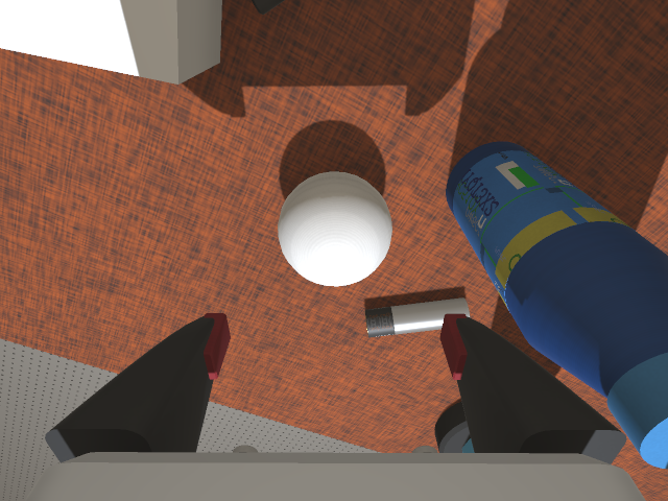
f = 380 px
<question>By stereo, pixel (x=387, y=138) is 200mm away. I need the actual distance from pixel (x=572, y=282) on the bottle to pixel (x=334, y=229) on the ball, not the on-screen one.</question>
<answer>Between pixel (x=572, y=282) on the bottle and pixel (x=334, y=229) on the ball, the distance is 90mm.</answer>
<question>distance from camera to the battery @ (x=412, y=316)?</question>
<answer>The battery @ (x=412, y=316) has a depth from the camera of 247mm.</answer>
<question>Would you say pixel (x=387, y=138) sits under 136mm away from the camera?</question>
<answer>Nope</answer>
